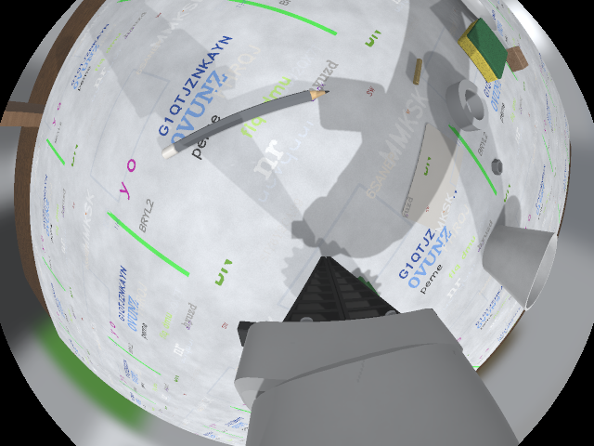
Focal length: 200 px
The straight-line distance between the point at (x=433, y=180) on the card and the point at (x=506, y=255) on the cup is 131 mm.
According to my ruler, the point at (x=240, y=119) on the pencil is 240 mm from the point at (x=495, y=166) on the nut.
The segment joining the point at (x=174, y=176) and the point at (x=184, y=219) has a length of 33 mm.
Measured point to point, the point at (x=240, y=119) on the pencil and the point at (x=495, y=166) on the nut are 240 mm apart.
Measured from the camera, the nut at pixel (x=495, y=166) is 120 mm away.
